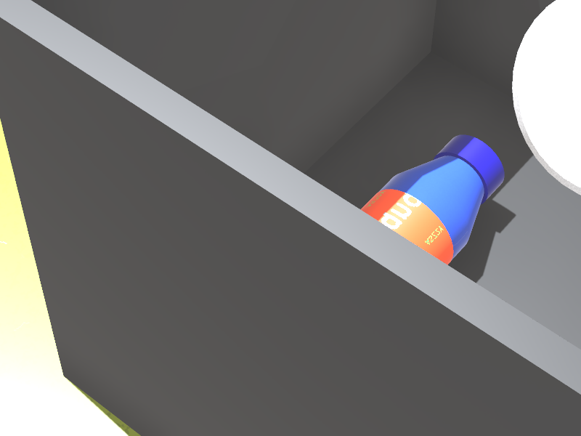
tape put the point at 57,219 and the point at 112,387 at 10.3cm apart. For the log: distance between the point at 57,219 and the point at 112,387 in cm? 10.3cm, as you mentioned.
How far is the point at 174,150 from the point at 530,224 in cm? It comes to 28.4cm.
